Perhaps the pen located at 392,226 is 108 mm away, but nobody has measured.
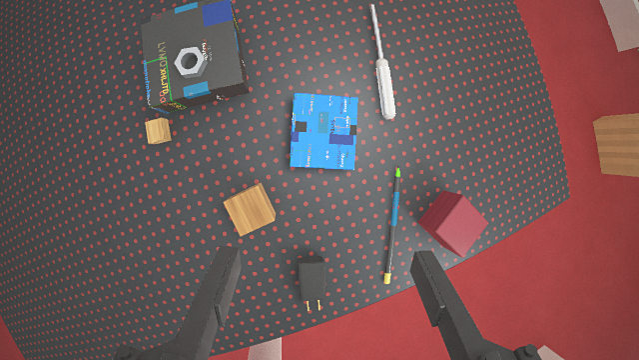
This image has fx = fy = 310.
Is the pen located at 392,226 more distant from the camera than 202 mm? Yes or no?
Yes
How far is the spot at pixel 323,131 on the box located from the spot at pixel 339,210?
92 mm
